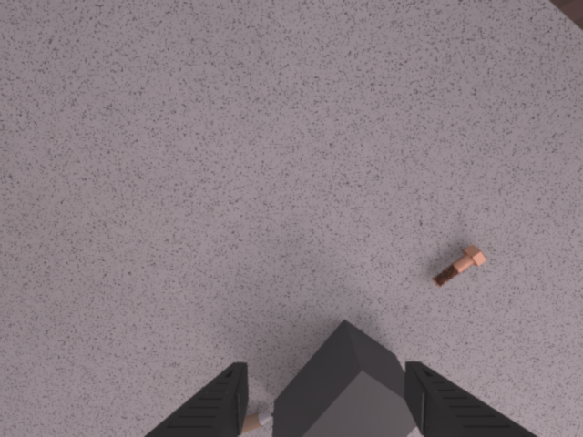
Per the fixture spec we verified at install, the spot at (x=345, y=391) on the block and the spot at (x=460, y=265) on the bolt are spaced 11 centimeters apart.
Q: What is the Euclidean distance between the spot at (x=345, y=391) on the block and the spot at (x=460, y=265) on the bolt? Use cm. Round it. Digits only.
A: 11
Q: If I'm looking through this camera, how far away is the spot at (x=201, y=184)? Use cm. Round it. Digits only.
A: 21
